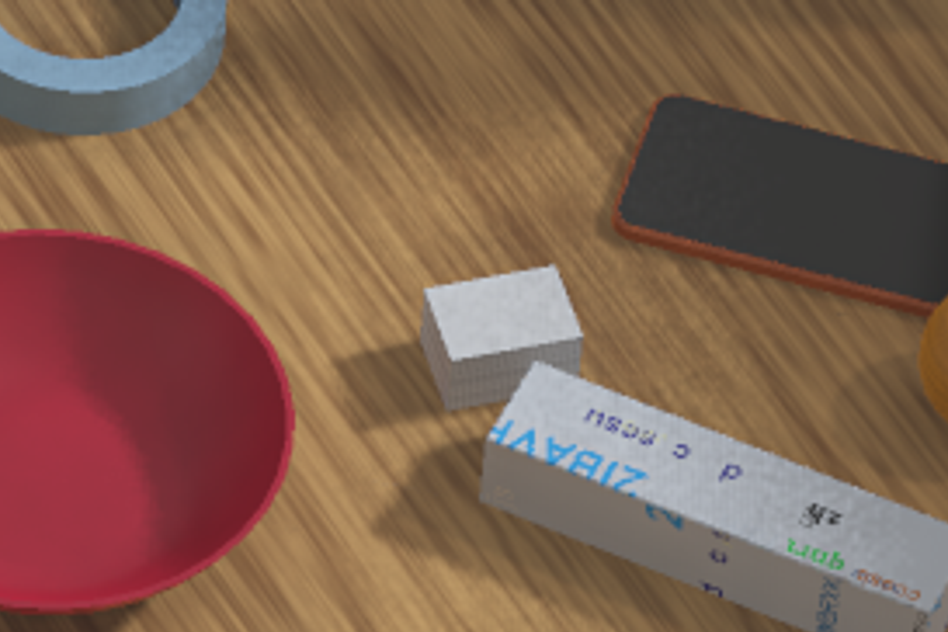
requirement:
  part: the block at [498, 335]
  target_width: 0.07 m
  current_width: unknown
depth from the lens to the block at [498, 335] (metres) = 3.54
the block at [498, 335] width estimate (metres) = 0.06
